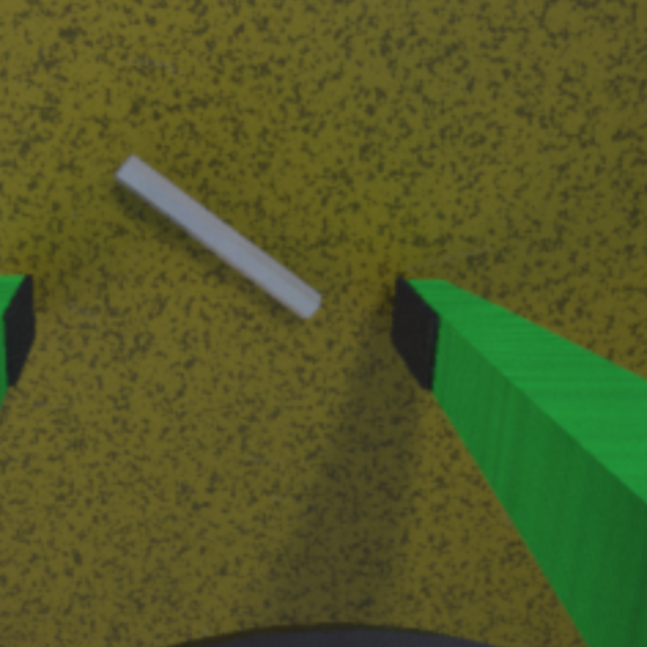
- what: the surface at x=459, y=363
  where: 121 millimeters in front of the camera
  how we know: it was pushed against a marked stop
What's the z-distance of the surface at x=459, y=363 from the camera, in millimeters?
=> The stated value is 121 millimeters.
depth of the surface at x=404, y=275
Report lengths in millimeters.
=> The depth is 145 millimeters.
